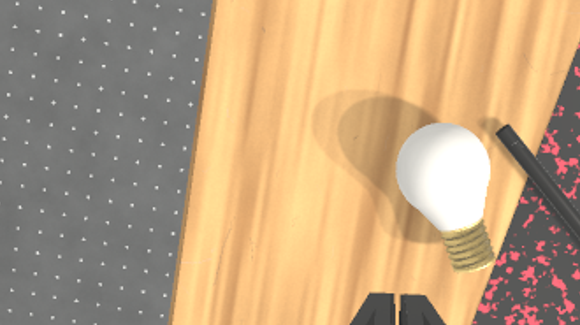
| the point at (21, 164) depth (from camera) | 95.5 centimetres |
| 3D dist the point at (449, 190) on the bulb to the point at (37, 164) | 88.1 centimetres |
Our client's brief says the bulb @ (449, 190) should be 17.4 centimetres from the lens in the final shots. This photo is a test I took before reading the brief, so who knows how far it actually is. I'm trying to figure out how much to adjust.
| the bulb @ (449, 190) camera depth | 16.5 centimetres |
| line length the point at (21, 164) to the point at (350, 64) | 86.1 centimetres |
